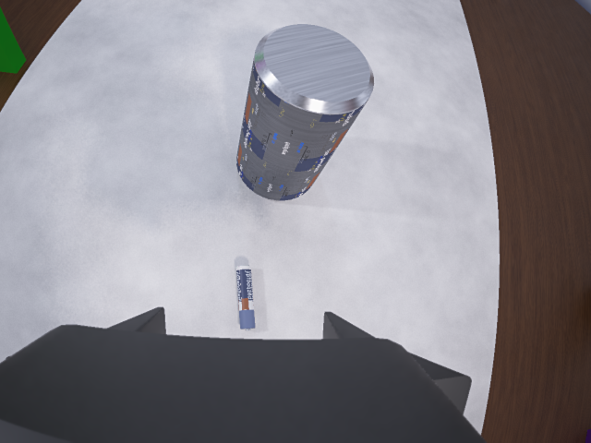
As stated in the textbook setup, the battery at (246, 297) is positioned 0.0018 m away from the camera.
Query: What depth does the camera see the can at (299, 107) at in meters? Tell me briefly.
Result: The camera is 0.16 m from the can at (299, 107).
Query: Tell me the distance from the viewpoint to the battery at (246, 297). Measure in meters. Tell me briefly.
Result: 0.0018 m can't be right. It looks like about 0.23 m.
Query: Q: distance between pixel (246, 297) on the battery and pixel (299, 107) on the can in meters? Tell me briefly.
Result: Around 0.13 m.
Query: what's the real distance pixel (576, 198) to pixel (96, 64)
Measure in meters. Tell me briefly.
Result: Just about 2.06 m.
